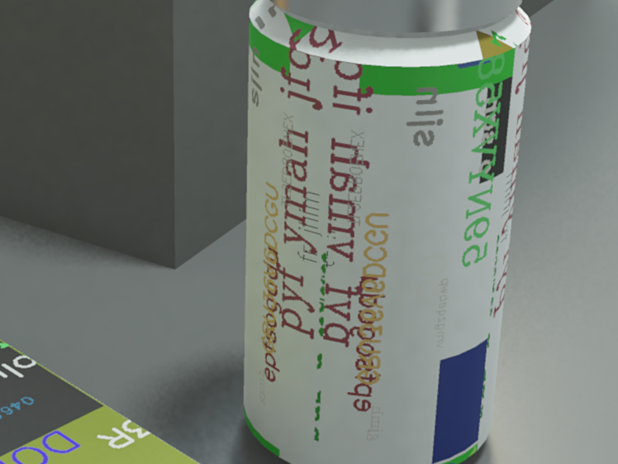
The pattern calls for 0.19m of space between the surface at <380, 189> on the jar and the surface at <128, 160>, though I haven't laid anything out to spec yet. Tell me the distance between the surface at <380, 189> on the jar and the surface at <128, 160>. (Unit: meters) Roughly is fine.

~0.16m

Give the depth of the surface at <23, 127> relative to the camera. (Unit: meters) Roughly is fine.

~0.52m

